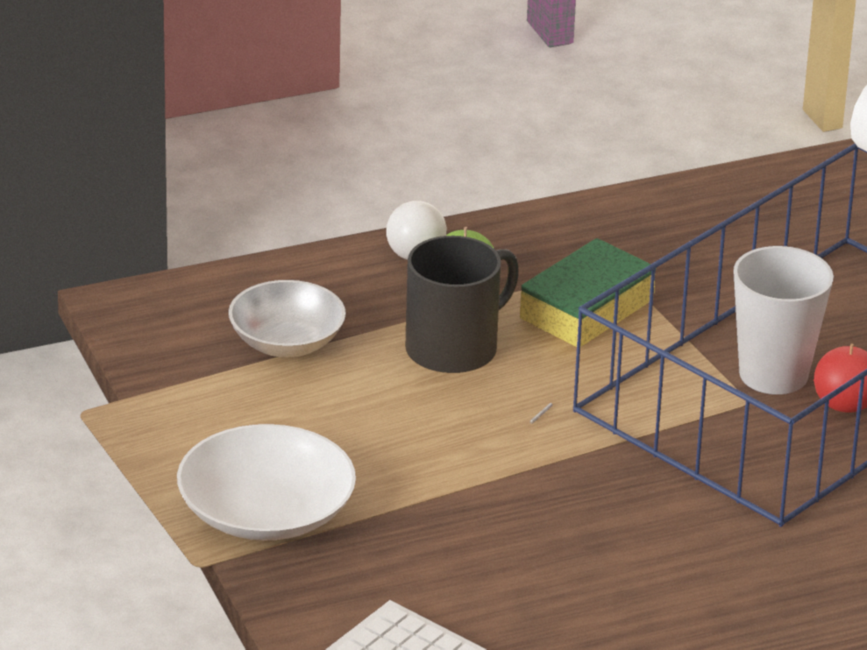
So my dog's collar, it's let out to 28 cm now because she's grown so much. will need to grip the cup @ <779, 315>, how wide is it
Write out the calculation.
Depth ~ 331.7 cm
Edges: (736, 320), (822, 320)
Span in the image = 822 - 736 = 86 px
Focal length ~ 3720 px
Physical span = depth * span in the image / focal length = 331.7 * 86 / 3720 = 7.7 cm
